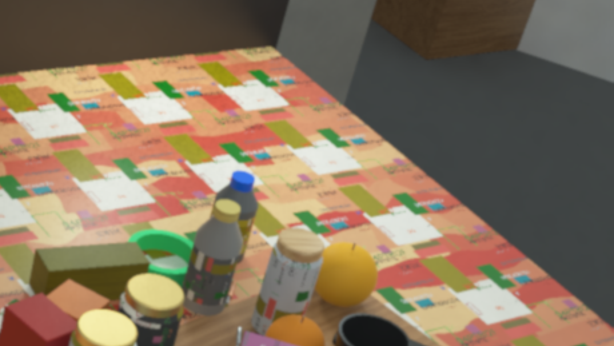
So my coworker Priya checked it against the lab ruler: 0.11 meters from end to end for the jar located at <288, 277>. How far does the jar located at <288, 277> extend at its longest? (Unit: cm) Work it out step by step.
True size: about 11.0 cm (your figure)
There's nothing to calculate: the length is 11.0 cm.
